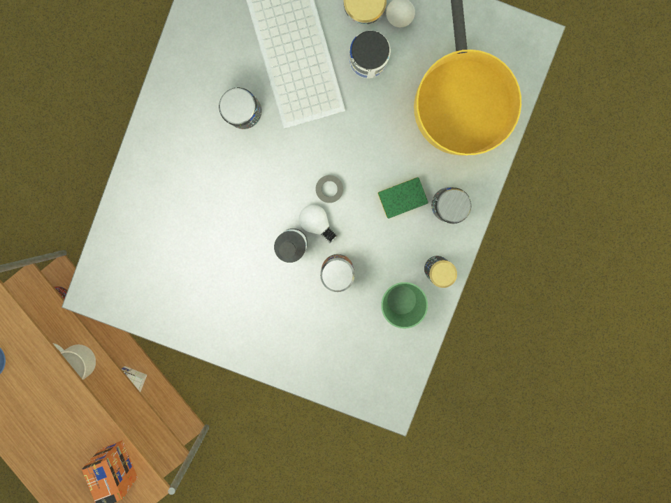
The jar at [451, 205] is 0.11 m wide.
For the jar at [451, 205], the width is 0.11 m.
